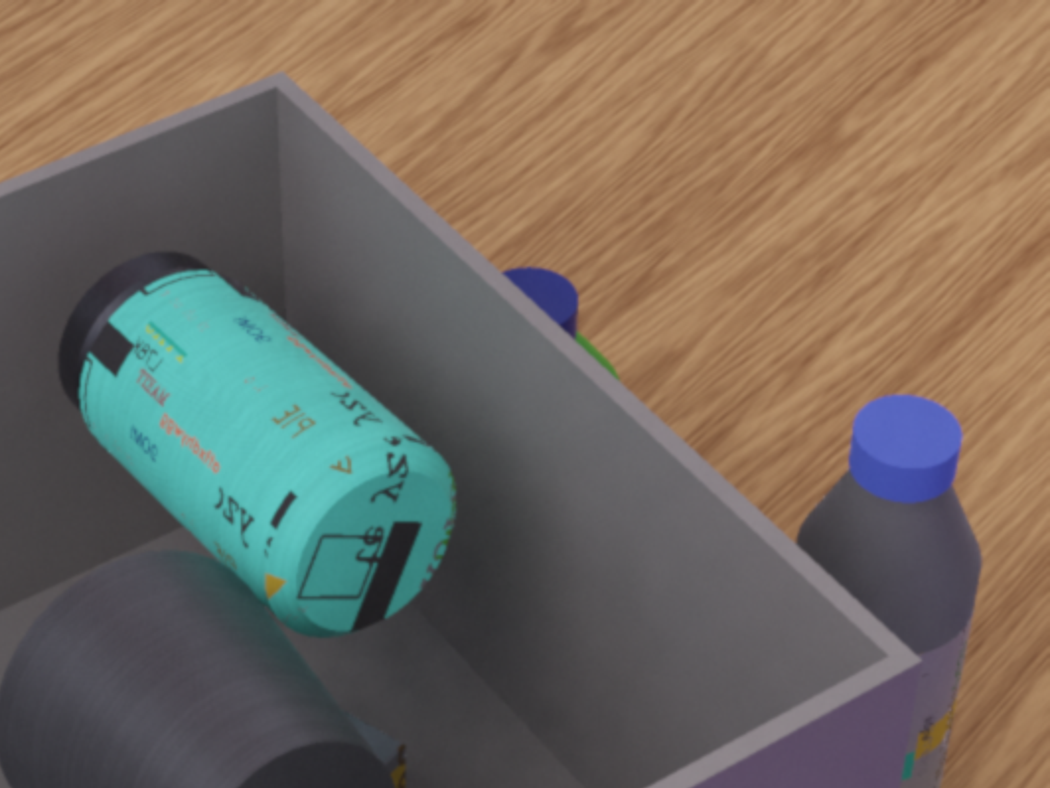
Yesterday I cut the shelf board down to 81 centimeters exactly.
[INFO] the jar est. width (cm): 6.2
